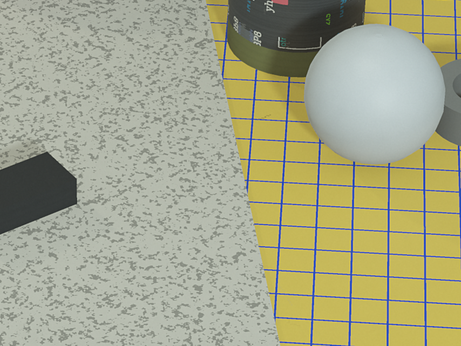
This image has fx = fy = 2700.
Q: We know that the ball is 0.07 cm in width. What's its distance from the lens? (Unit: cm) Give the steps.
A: 0.07 cm can't be right, so I'll go by the picture.
True size ≈ 6.6 cm
Edge pixels: (304, 87), (444, 100)
Size in the image = √((444 - 304)² + (100 - 87)²) = 141 px
Depth = focal length × true size / size in the image = 2700 × 6.6 / 141 = 126.4 cm
